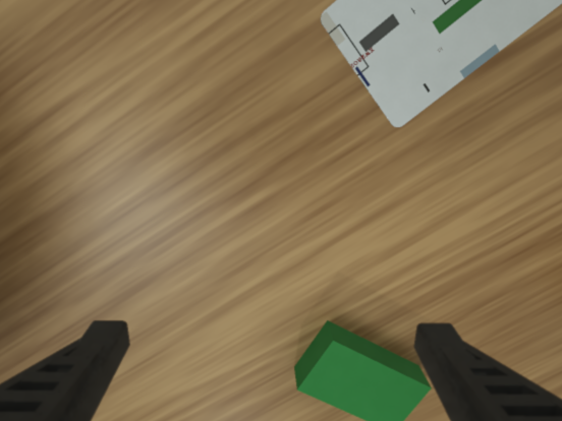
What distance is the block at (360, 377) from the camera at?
about 194 mm
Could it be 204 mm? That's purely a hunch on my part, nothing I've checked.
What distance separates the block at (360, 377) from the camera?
about 194 mm
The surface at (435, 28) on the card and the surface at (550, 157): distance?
about 75 mm
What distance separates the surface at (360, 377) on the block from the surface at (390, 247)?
about 62 mm
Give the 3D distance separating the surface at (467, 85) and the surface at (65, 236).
about 179 mm
